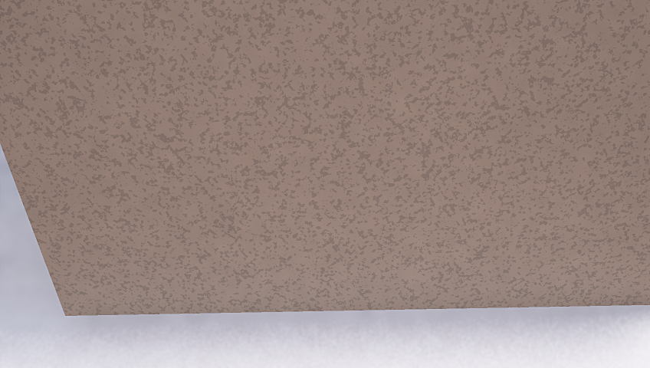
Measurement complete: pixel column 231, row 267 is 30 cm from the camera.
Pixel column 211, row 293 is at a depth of 31 cm.
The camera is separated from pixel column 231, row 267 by 30 cm.
